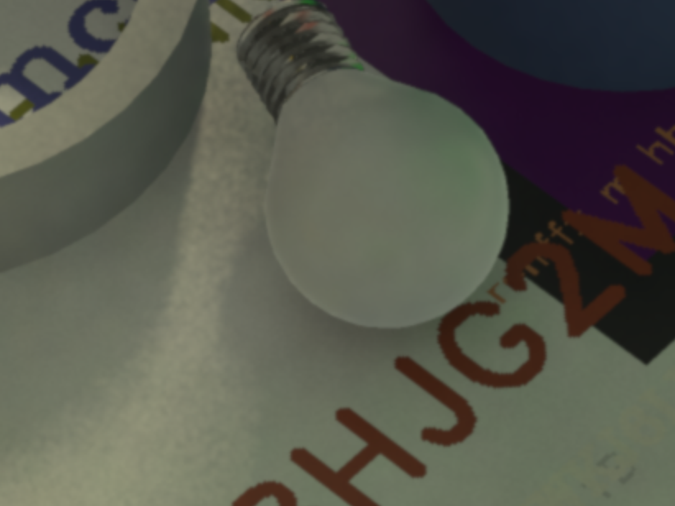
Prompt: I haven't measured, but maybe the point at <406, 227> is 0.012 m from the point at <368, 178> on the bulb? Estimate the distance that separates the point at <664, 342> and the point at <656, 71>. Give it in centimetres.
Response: 5.1 centimeters.

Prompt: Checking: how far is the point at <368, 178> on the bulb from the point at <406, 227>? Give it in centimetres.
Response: 0.9 centimeters.

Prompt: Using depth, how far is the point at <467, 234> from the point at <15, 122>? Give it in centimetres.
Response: 7.5 centimeters.

